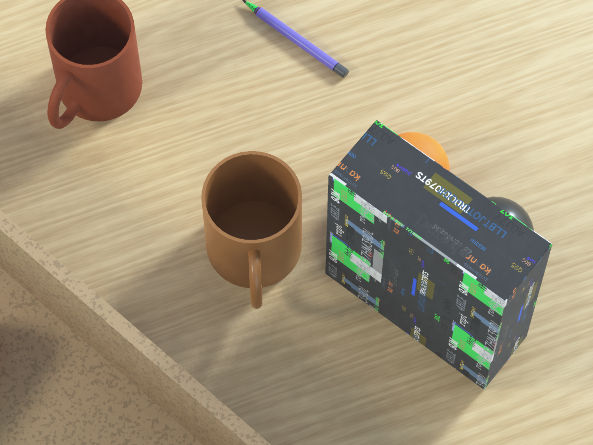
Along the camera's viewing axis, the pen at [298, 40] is 199 cm out.
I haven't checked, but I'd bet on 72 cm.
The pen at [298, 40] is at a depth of 199 cm.
